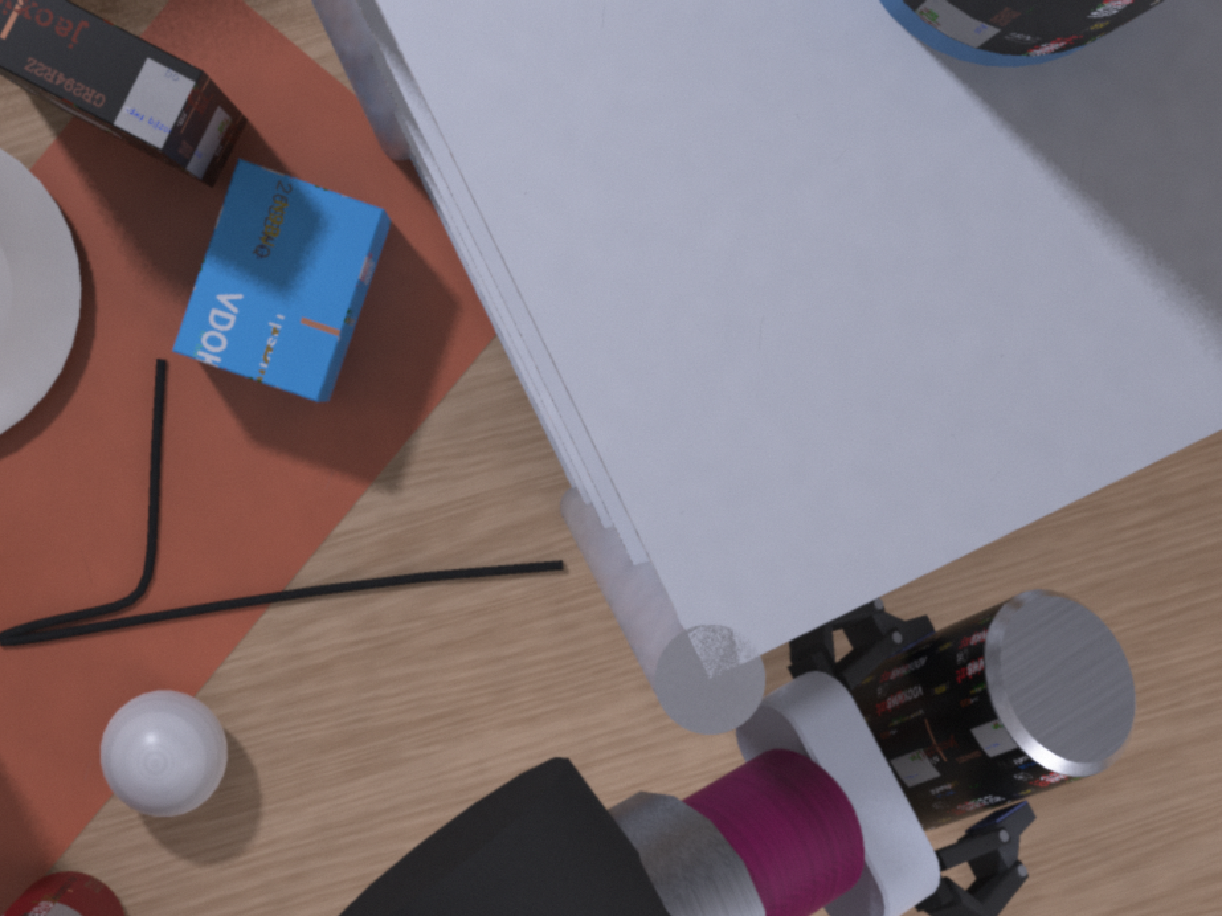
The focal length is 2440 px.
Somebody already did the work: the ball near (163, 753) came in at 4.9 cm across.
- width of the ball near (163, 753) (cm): 4.9
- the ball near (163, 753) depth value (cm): 94.7
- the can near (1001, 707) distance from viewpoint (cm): 80.7
